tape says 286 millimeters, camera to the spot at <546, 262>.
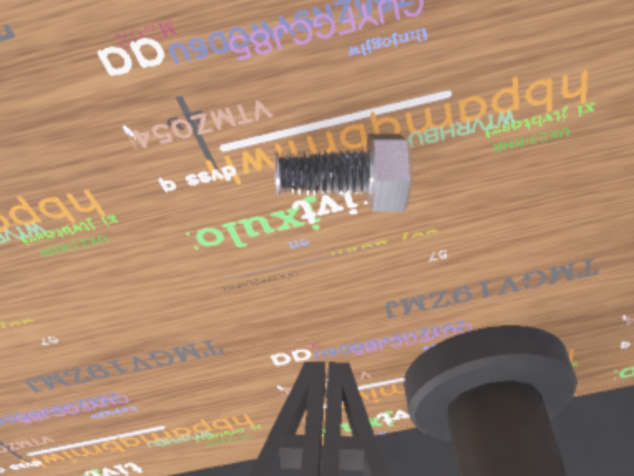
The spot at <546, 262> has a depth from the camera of 286 millimeters.
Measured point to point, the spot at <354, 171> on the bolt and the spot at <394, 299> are 92 millimeters apart.
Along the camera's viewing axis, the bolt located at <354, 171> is 220 millimeters out.
